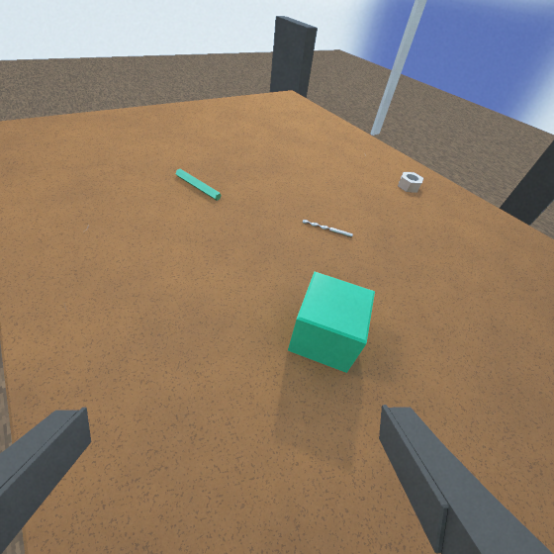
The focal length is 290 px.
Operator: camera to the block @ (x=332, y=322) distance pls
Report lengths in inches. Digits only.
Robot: 7
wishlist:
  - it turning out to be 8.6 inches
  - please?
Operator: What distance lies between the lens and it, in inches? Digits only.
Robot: 7
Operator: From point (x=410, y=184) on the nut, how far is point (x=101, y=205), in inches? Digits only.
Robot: 13.9
